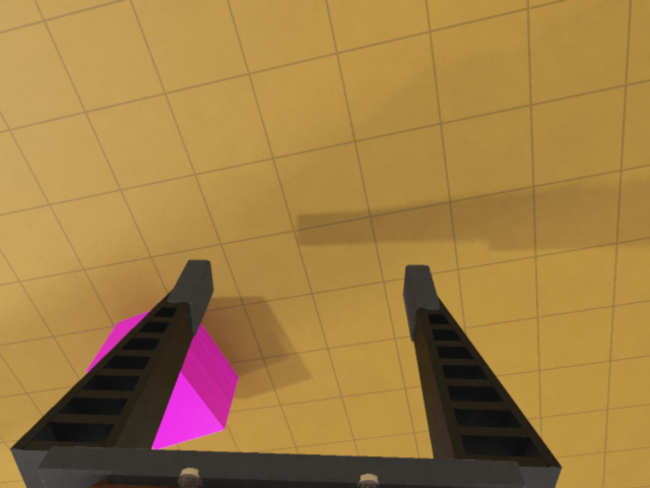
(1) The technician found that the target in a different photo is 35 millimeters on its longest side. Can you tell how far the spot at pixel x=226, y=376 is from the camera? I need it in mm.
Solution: The depth at the spot at pixel x=226, y=376 is 232 millimeters.
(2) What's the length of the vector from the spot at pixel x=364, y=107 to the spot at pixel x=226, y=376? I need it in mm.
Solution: From the spot at pixel x=364, y=107 to the spot at pixel x=226, y=376 it is 136 millimeters.
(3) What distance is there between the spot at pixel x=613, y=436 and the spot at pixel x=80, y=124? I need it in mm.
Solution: The vector from the spot at pixel x=613, y=436 to the spot at pixel x=80, y=124 has a length of 281 millimeters.
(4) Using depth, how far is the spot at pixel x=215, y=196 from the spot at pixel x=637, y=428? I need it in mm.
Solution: The spot at pixel x=215, y=196 and the spot at pixel x=637, y=428 are 231 millimeters apart.
